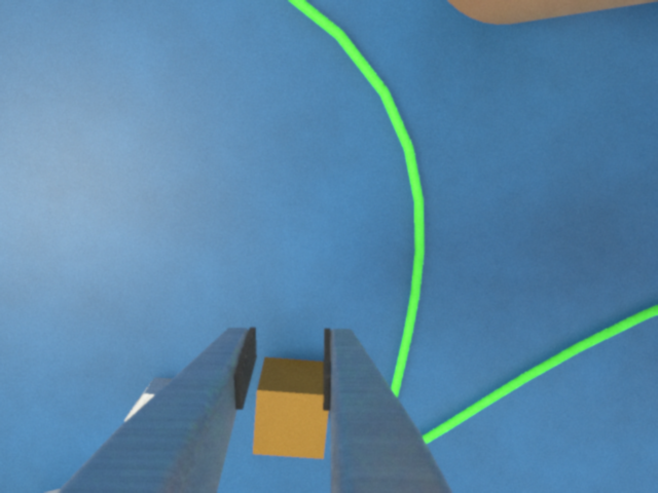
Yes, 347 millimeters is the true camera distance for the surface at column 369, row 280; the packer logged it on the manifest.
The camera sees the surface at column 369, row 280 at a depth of 347 millimeters.
